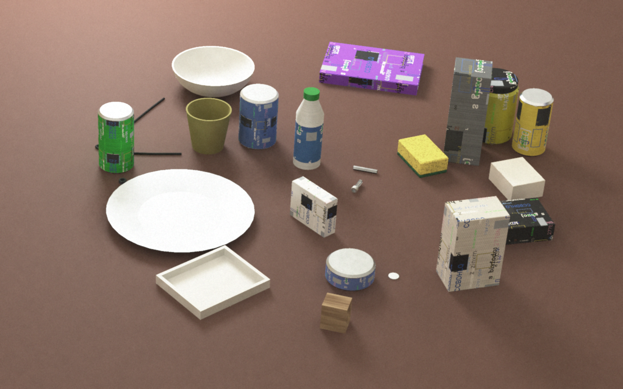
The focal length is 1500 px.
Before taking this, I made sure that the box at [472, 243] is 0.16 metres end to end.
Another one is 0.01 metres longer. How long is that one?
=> 0.17 metres
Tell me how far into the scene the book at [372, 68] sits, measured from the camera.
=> 3.17 metres
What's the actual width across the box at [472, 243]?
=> 0.11 metres
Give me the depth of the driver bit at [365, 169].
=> 2.87 metres
